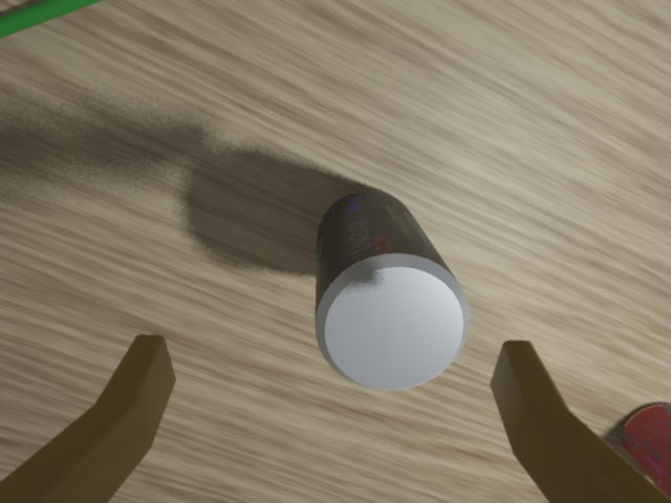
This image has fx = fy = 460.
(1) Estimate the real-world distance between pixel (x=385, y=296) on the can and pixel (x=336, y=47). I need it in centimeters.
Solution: 15.8 cm
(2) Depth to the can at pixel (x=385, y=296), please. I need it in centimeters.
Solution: 18.4 cm
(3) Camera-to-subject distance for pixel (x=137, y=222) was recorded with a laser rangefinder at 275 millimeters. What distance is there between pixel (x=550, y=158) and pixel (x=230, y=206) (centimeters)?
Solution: 19.3 cm
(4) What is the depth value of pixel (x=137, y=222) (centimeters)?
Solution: 27.5 cm
